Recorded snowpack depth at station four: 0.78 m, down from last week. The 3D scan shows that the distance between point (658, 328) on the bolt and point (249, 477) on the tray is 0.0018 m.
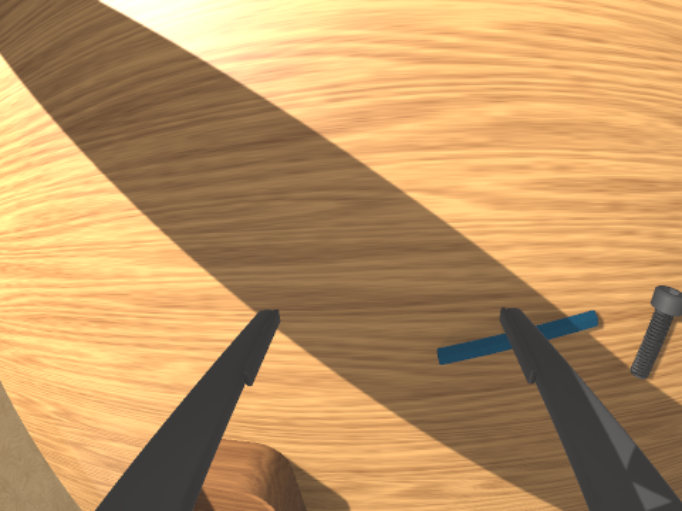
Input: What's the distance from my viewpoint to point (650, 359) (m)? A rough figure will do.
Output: The camera is 0.15 m from point (650, 359).
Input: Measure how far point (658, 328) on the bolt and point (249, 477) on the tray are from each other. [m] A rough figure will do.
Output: Roughly 0.23 m. The 0.0018 m figure must have the wrong number or unit.
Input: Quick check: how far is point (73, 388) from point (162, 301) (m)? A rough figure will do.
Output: Looks like 0.14 m.
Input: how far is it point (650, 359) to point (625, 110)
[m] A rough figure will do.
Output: Somewhere around 0.12 m.
